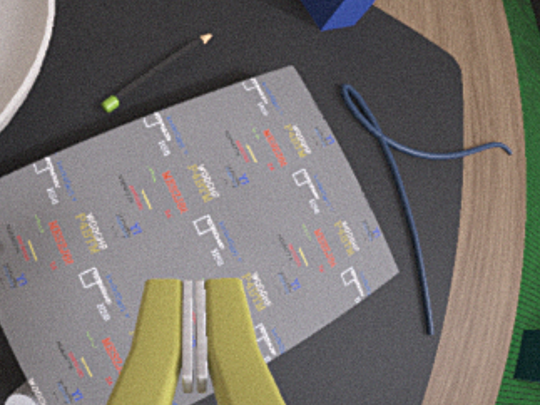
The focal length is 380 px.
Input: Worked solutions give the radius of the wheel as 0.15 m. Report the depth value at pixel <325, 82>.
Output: 0.263 m
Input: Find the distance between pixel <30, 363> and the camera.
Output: 0.138 m
